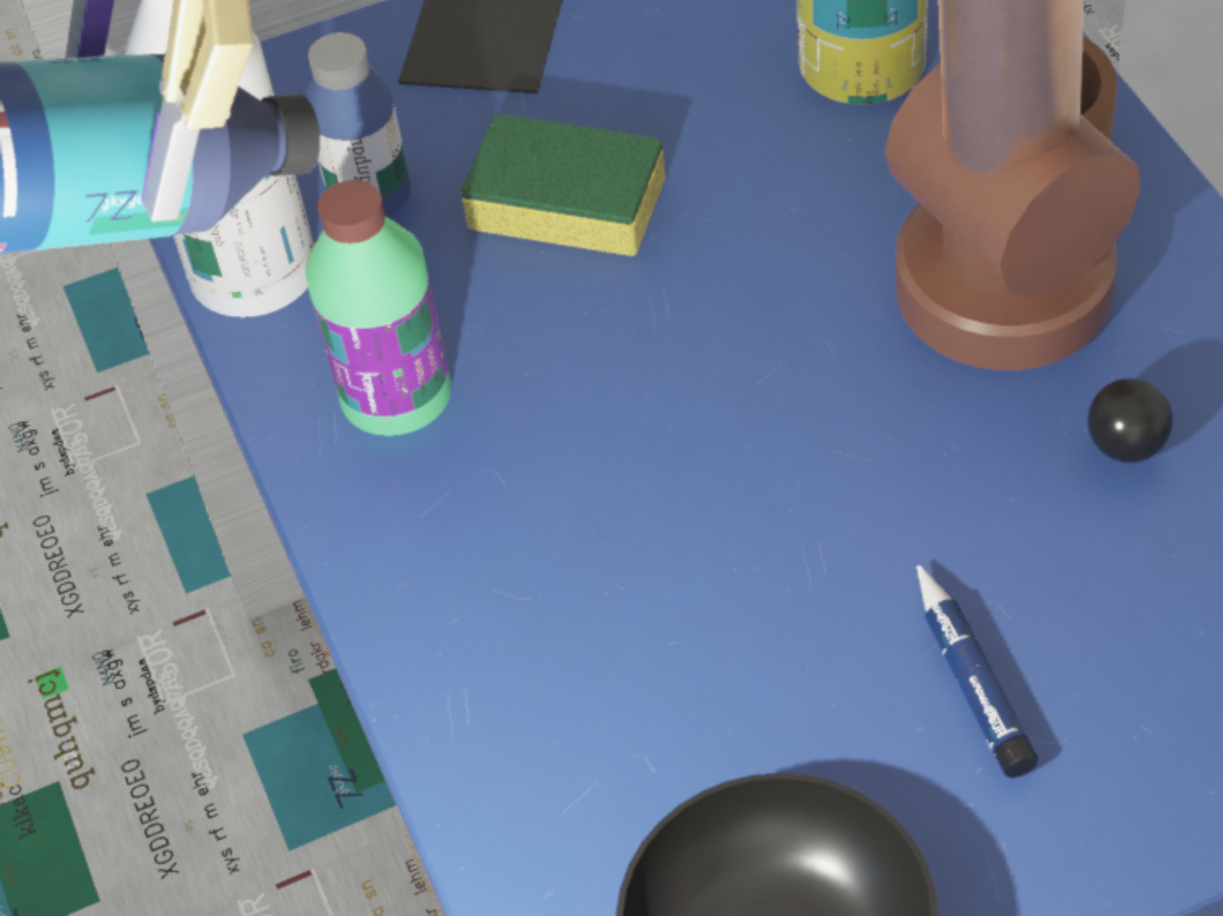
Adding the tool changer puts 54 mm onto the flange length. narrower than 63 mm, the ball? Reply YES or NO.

YES

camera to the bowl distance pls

Depth: 1056 mm.

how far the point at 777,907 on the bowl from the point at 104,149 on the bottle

About 449 mm apart.

